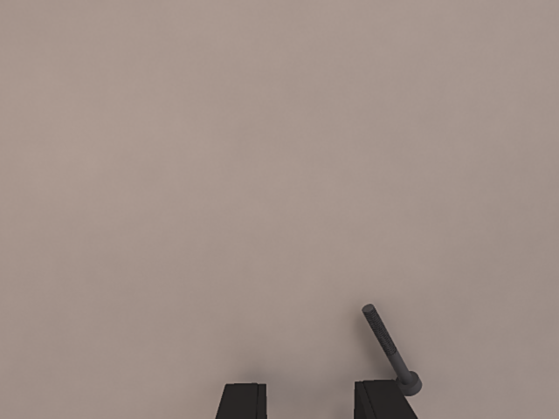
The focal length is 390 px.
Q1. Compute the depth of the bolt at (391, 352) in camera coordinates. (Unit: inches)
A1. 4.6 inches

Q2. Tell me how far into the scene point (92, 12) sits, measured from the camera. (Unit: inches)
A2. 4 inches

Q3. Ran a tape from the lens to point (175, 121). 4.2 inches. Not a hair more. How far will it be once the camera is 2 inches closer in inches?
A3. 2.2 inches

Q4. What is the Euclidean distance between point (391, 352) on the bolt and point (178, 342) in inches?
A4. 2.5 inches

